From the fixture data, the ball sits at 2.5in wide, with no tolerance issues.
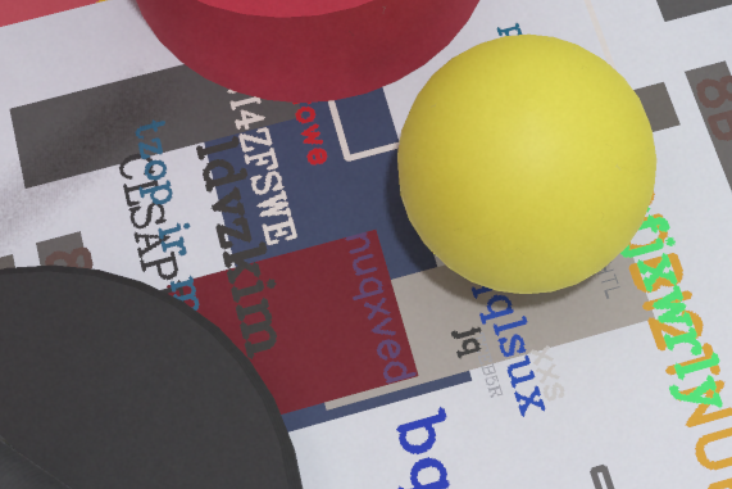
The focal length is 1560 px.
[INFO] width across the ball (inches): 2.5
